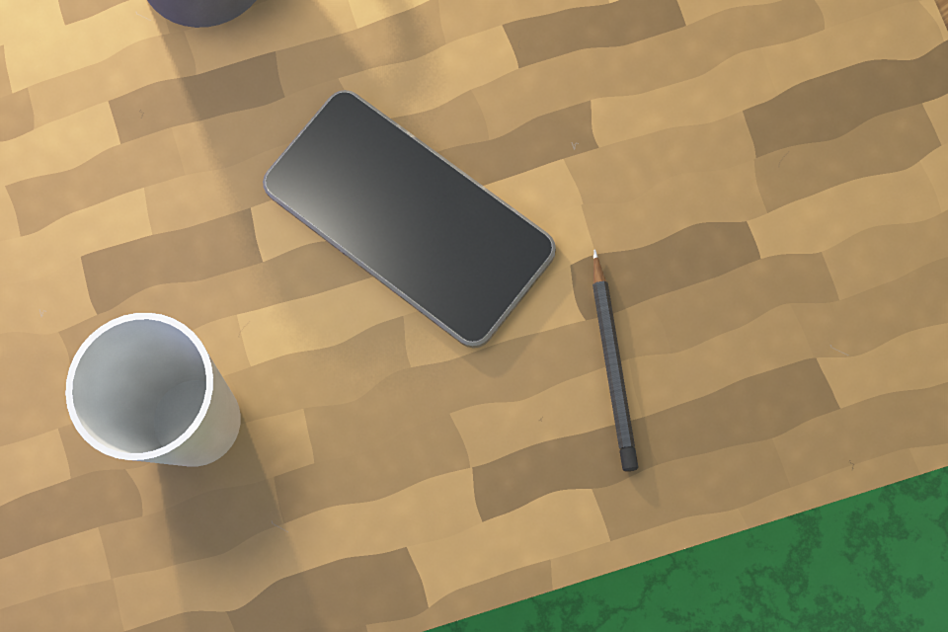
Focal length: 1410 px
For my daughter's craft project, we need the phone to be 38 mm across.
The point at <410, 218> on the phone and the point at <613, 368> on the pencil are 134 mm apart.
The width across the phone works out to 74 mm.
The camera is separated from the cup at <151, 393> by 725 mm.
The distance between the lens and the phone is 747 mm.
